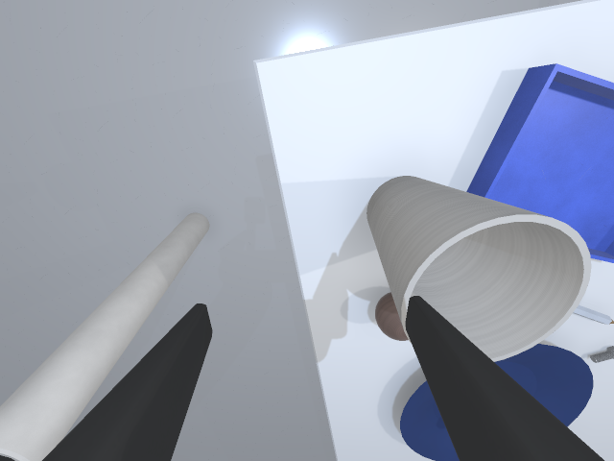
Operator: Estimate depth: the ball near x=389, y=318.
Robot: about 227 millimeters
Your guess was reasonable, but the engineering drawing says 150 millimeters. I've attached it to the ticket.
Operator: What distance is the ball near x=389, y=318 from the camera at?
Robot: 150 millimeters
